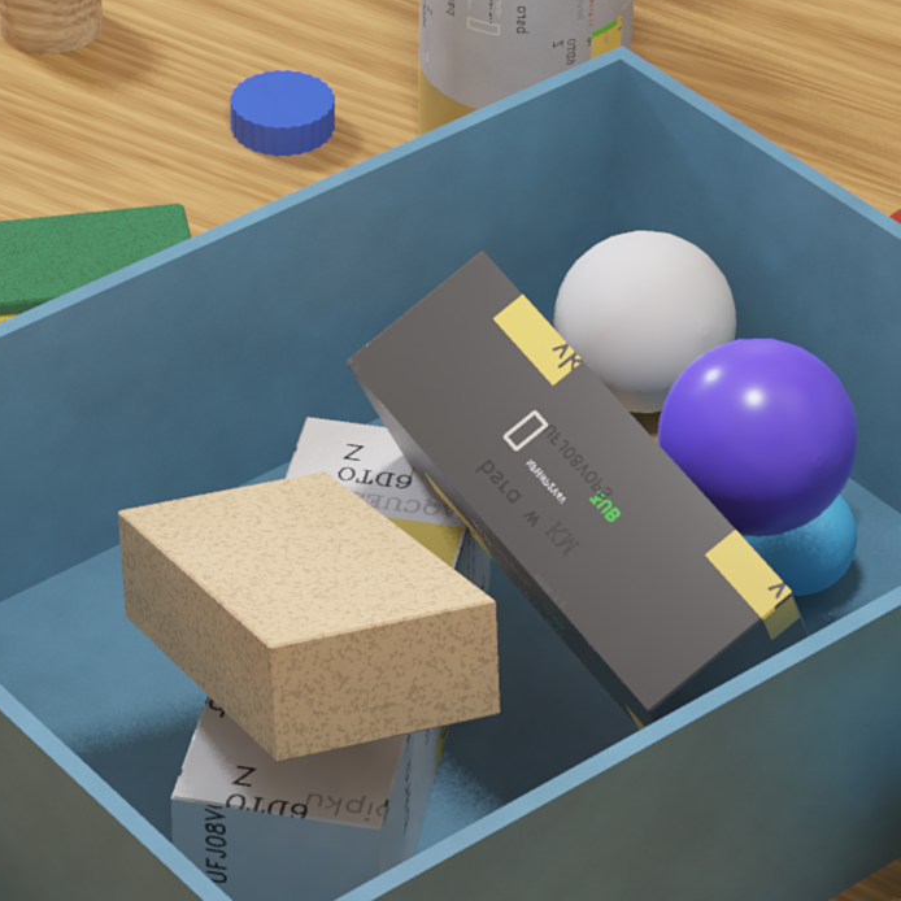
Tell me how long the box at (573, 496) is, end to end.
roughly 0.16m
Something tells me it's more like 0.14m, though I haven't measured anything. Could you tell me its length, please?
roughly 0.16m
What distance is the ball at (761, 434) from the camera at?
roughly 1.3m
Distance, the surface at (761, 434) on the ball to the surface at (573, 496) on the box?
roughly 0.07m
